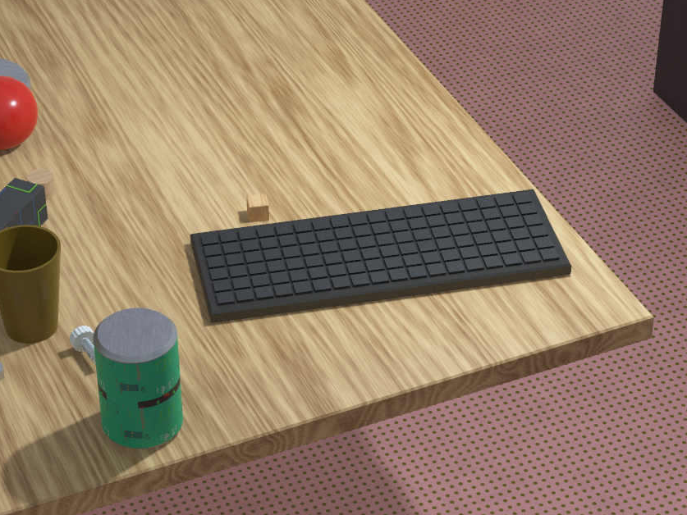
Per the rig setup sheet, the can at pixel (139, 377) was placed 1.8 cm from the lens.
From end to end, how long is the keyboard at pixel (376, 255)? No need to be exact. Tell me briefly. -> 0.4 m.
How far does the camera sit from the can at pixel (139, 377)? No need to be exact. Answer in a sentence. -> About 1.8 m, going by the photo. Is 1.8 cm a typo?
